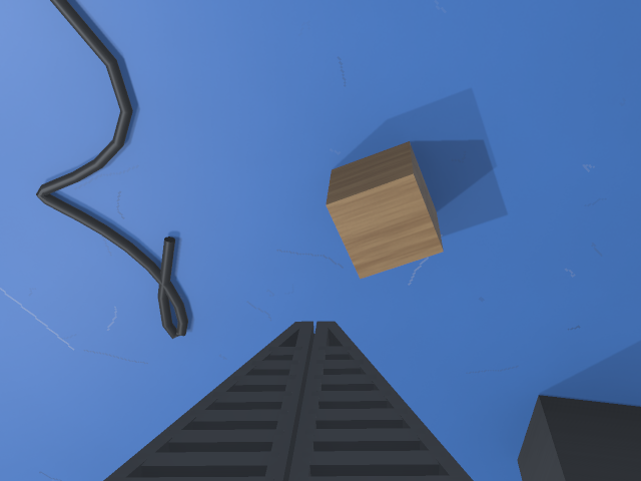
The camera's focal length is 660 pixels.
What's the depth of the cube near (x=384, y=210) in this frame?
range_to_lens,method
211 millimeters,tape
211 millimeters.
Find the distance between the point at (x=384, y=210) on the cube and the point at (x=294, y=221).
48 millimeters.
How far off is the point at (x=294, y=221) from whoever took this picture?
249 millimeters.
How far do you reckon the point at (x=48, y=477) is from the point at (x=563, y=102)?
285 millimeters.
